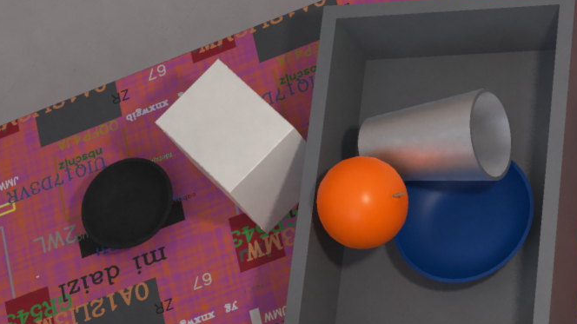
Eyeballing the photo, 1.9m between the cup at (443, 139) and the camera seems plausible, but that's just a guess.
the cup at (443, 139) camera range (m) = 1.8
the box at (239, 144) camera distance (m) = 1.8
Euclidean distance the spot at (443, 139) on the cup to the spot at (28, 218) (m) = 0.4
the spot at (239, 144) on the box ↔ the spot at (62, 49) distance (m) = 1.4
